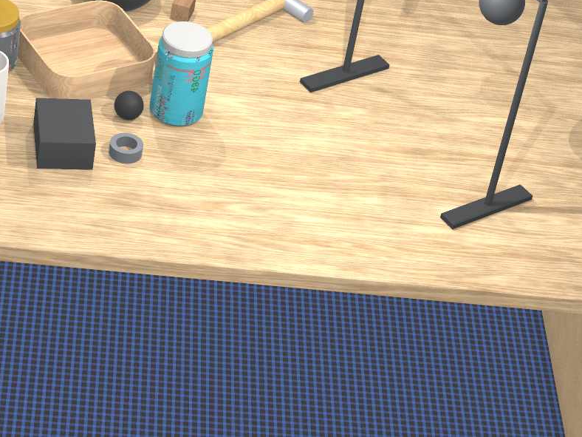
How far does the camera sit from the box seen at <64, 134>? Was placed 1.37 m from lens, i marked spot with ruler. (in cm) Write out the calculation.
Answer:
Depth = 137.0 cm (as stated)
There's nothing to calculate: the depth is 137.0 cm.
